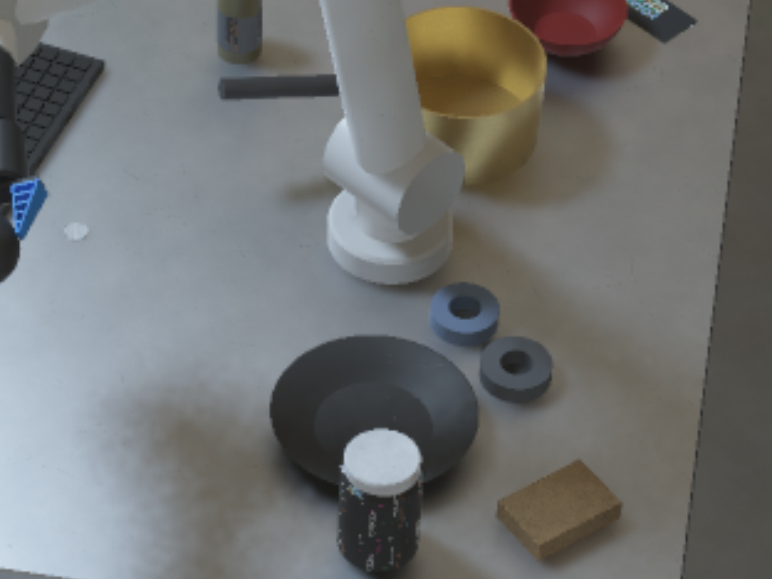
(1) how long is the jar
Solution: Roughly 13 cm.
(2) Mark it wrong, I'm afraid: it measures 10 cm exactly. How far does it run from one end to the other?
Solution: 10 cm.
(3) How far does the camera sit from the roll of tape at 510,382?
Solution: 232 cm from the camera.
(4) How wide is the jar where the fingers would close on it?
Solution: 5 cm
